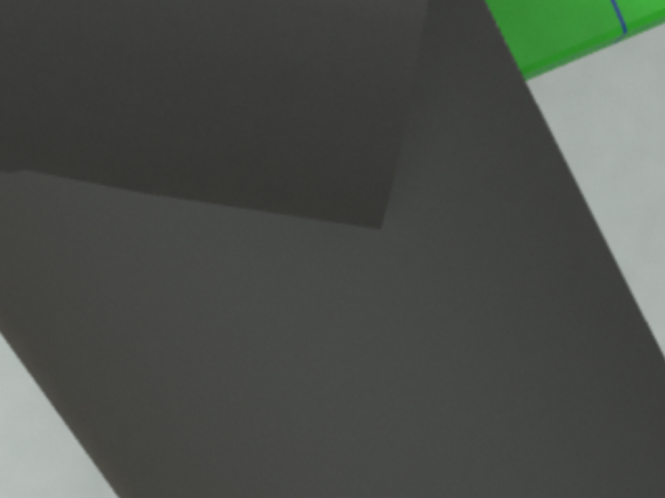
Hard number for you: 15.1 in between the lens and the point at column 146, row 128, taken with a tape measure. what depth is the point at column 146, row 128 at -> 15.1 in, going by the figure you gave.
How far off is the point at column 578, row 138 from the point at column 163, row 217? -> Straight line: 65.6 in.
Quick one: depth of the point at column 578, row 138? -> The depth is 81.4 in.
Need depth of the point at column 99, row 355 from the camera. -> That's 17.3 in.
